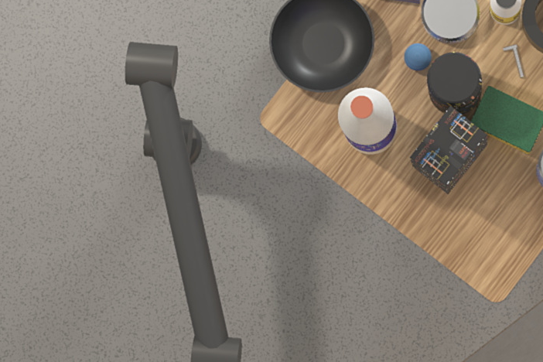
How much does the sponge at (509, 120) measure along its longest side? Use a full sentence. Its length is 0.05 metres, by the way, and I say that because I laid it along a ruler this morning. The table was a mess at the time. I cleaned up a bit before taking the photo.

Along its longest axis, the sponge at (509, 120) measures 0.05 metres.

